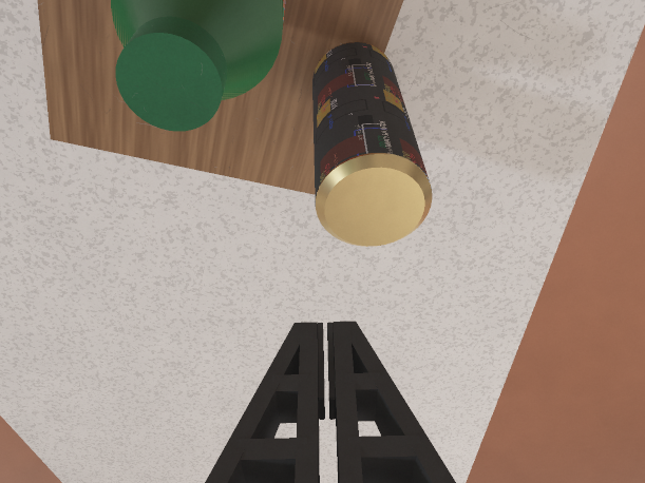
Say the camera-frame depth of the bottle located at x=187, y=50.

roughly 0.14 meters

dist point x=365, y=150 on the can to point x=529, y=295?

roughly 0.33 meters

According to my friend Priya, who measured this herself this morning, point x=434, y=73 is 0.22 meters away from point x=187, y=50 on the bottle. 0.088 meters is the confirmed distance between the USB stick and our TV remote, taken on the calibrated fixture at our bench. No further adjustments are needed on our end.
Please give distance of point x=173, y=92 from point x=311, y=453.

roughly 0.11 meters

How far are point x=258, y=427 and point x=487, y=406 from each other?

roughly 0.59 meters

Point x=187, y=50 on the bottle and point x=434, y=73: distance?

0.22 meters

